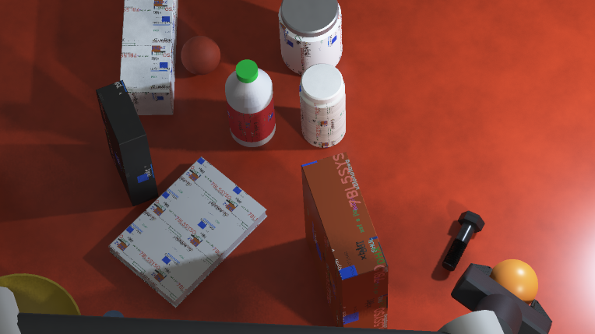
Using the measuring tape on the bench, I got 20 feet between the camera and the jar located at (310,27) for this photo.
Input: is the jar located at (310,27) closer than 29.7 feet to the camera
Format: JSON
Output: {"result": true}
